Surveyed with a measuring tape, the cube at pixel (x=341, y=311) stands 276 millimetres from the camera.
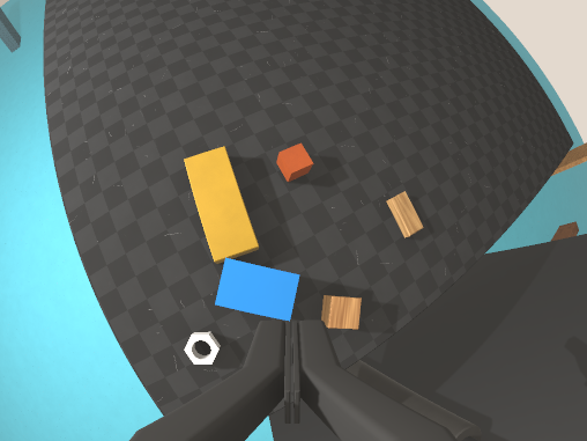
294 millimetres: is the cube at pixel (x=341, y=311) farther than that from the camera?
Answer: No
